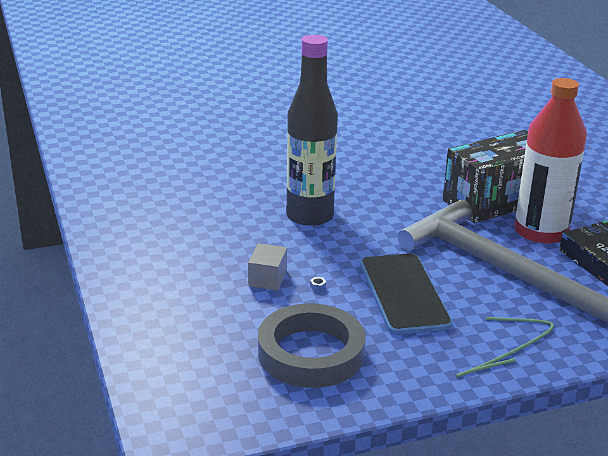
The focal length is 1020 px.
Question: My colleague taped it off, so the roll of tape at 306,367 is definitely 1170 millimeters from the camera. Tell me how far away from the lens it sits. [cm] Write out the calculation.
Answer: Depth = 117.0 cm, as given
Answer: 117.0 cm
